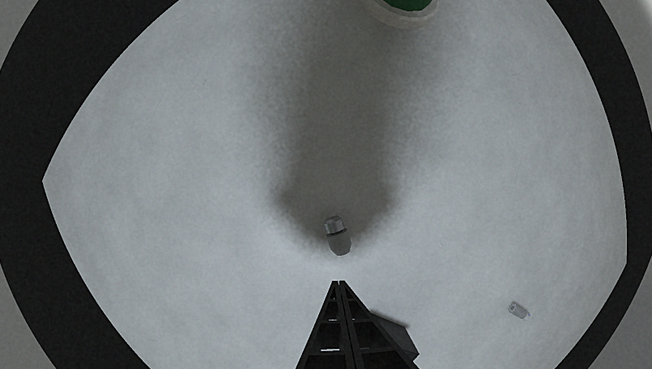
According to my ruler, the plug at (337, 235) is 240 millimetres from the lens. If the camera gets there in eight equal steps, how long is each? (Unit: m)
0.03
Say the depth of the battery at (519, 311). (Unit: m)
0.261
